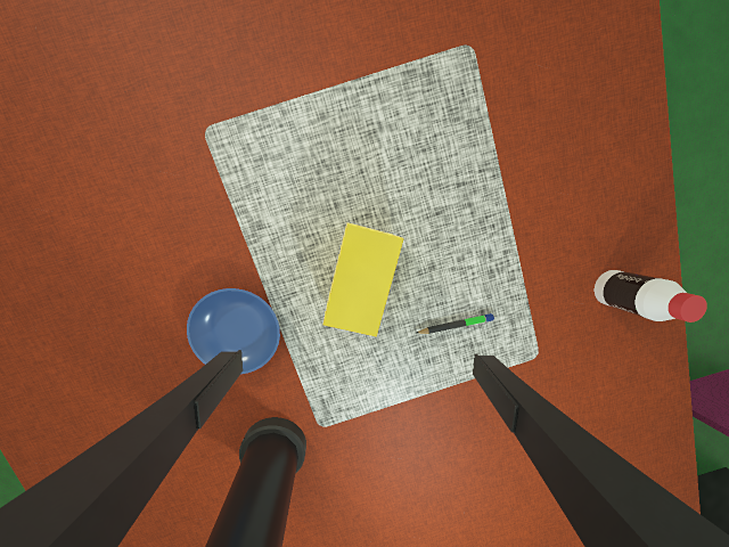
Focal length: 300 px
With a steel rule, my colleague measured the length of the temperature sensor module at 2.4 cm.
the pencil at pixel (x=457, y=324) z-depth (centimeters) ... 41
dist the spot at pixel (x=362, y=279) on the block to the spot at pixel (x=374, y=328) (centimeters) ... 5.7
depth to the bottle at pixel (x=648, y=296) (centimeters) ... 35.2
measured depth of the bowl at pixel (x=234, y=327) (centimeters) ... 39.6
